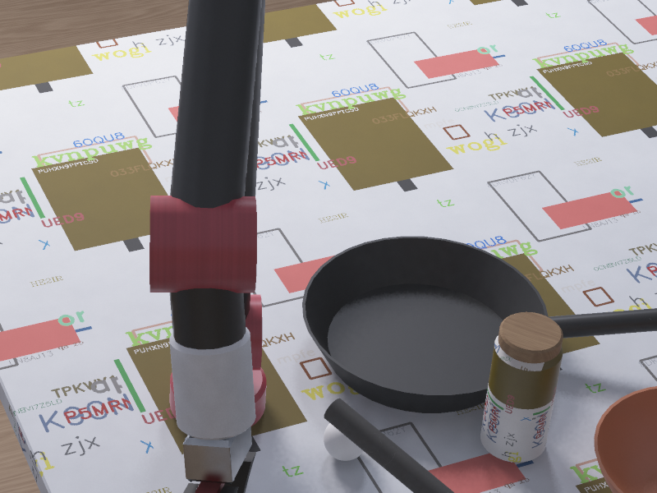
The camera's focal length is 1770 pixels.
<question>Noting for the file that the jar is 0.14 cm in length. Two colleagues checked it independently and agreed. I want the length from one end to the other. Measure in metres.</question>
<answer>About 0.14 m, going by the photo. Is 0.14 cm a typo?</answer>
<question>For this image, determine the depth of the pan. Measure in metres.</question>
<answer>I'd estimate 1.77 m.</answer>
